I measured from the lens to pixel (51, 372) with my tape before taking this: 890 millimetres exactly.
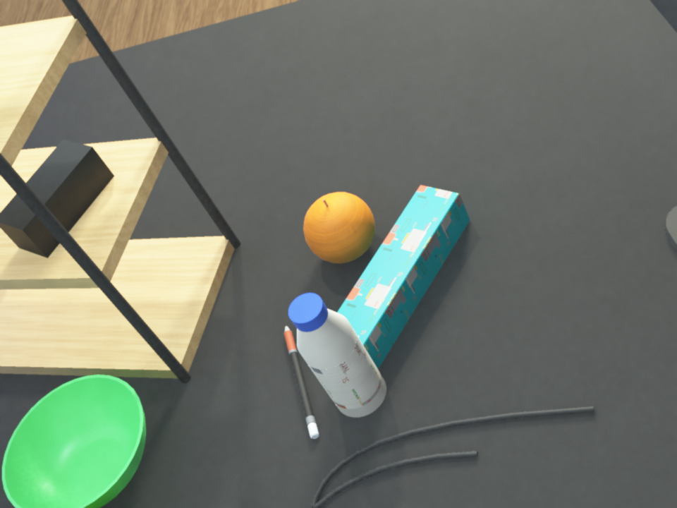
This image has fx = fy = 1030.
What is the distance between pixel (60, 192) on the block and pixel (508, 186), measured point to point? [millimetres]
approximately 353 millimeters
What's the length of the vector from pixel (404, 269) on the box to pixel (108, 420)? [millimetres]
approximately 267 millimeters
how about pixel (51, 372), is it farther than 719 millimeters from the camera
yes
